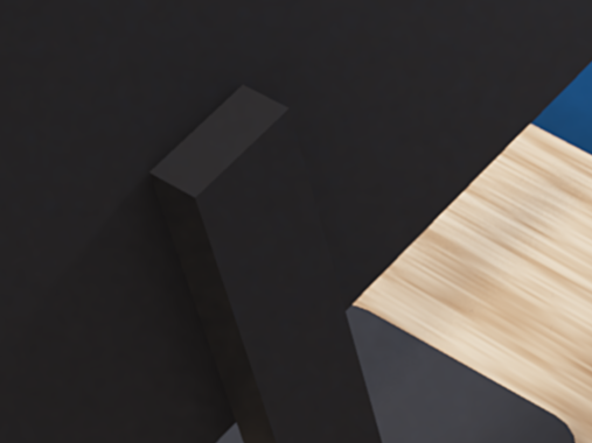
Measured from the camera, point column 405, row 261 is 129.2cm away.
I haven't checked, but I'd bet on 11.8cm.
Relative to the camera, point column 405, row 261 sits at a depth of 129.2cm.
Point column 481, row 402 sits 121cm from the camera.
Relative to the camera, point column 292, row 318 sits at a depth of 104.6cm.
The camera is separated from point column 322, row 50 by 103cm.
